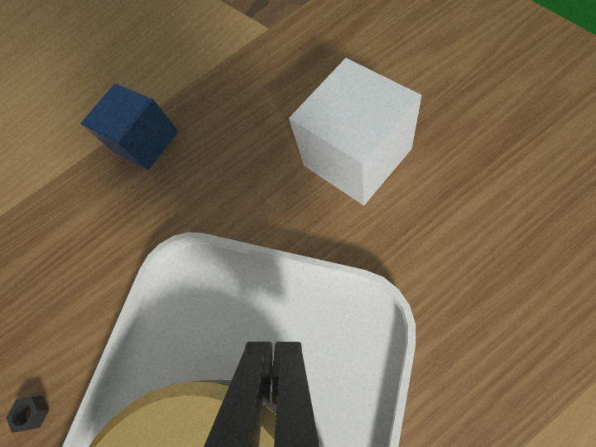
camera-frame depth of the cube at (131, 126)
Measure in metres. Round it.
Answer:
approximately 0.18 m
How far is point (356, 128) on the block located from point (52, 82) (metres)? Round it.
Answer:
approximately 0.22 m
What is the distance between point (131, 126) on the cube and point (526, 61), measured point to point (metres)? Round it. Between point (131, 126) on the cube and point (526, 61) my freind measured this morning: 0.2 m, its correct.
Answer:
0.2 m
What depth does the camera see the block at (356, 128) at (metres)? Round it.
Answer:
approximately 0.14 m
